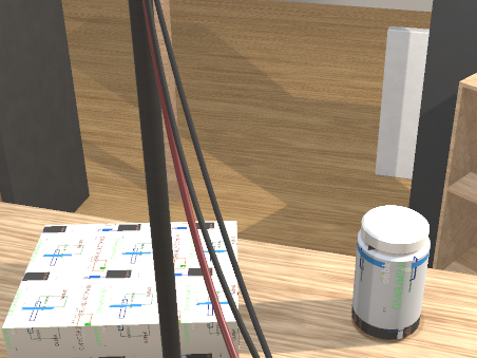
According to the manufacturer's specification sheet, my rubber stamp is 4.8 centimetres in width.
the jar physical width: 6.7 centimetres.
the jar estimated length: 13.2 centimetres.
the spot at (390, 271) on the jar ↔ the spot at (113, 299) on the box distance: 26.5 centimetres.
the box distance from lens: 66.3 centimetres.
